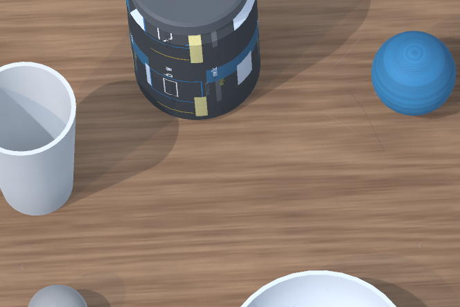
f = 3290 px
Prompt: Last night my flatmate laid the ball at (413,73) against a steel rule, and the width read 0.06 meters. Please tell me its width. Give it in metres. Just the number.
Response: 0.06

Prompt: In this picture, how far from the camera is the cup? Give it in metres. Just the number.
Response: 2.34

